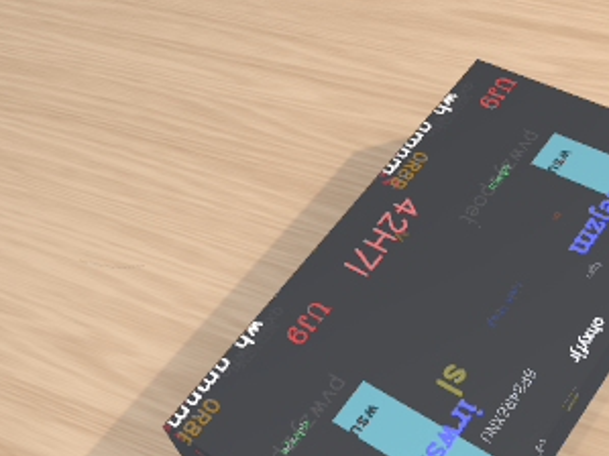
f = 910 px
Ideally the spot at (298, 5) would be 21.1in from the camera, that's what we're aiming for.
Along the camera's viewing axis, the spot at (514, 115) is 10.1in out.
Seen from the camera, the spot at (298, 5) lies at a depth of 13.4in.
